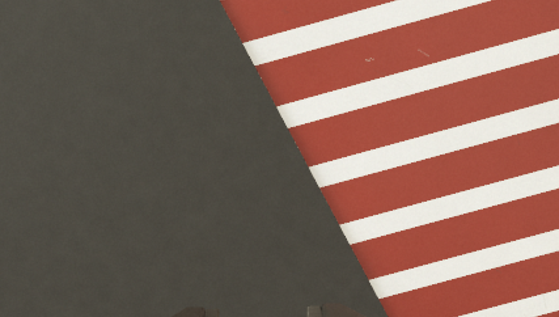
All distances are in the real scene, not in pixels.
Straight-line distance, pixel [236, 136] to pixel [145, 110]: 3cm.
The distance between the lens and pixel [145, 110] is 22.7cm.
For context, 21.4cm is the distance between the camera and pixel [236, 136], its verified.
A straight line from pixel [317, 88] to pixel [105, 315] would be 9.6cm long.
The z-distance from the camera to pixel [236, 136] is 21.4cm.
